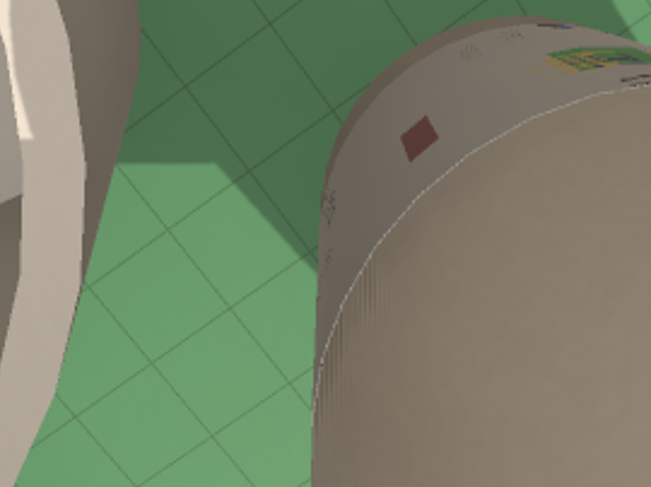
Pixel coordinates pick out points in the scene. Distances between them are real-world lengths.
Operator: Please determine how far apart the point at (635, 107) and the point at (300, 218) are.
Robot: From the point at (635, 107) to the point at (300, 218) it is 8.1 cm.
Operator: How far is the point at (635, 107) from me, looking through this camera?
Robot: Along the camera's viewing axis, the point at (635, 107) is 6.3 cm out.
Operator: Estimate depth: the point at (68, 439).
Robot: The point at (68, 439) sits 14.9 cm from the camera.
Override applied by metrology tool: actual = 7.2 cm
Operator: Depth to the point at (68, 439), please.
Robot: Measured from the camera, the point at (68, 439) is 7.2 cm away.
